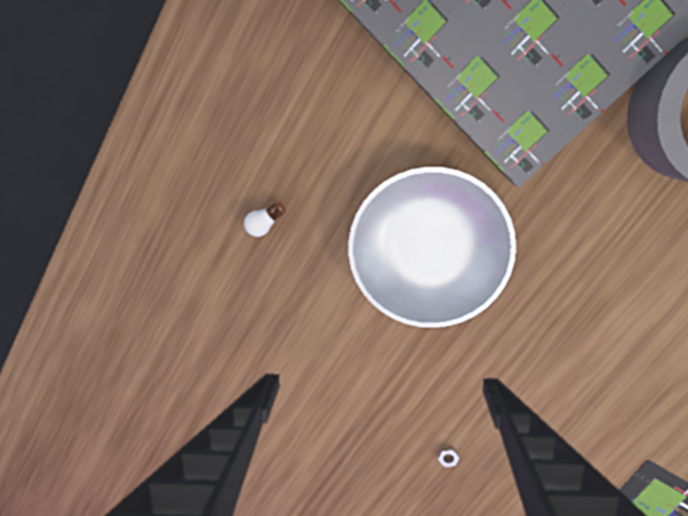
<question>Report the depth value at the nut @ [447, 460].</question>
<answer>About 0.456 meters.</answer>
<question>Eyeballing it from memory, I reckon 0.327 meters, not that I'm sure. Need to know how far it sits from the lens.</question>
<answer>About 0.456 meters.</answer>
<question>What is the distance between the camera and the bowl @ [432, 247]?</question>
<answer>About 0.404 meters.</answer>
